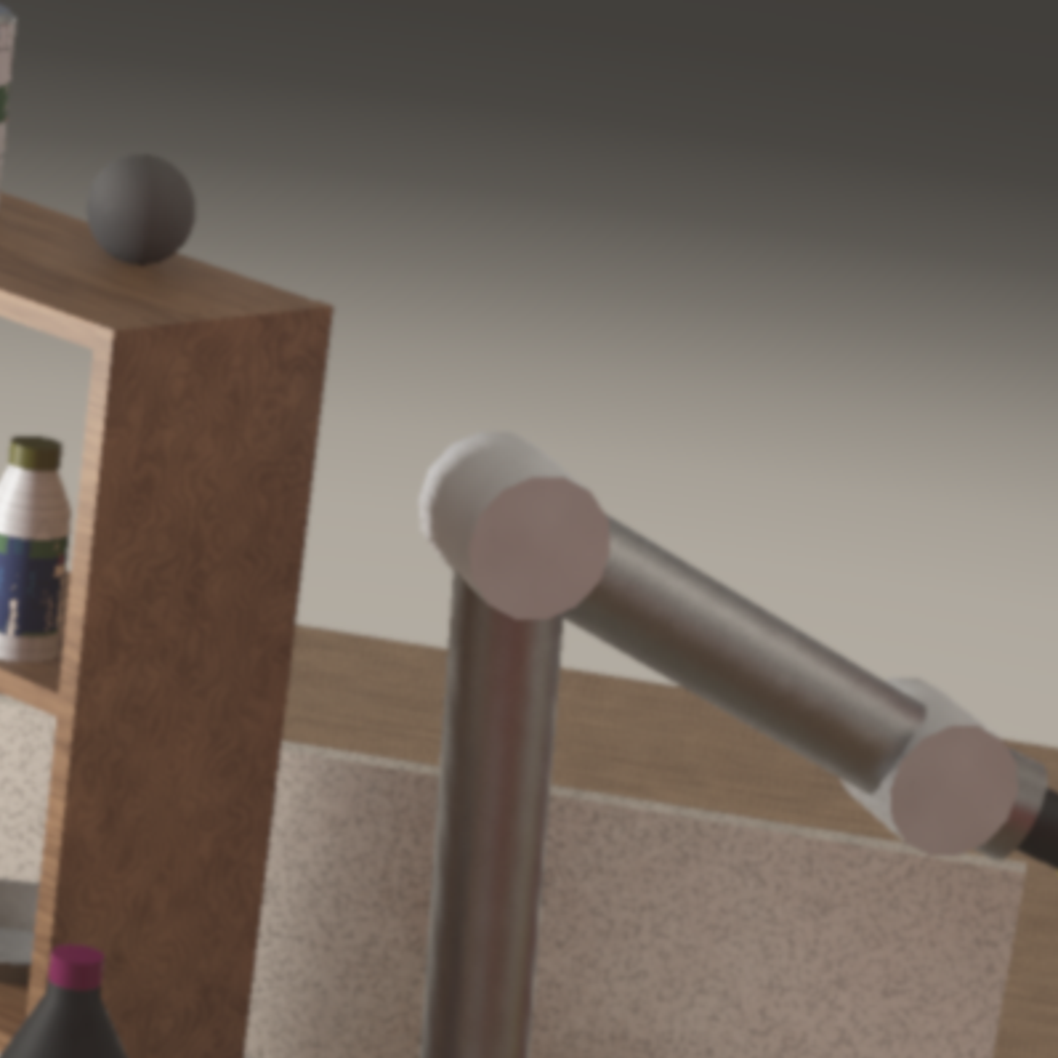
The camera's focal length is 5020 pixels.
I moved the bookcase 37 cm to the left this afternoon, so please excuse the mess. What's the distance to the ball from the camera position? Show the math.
Physical span ≈ 6.1 cm
Edges: (89, 210), (195, 210)
Span in the image = 195 − 89 = 106 px
Distance from the camera = focal length × physical span ÷ span in the image = 5020 × 6.1 ÷ 106 = 288.9 cm
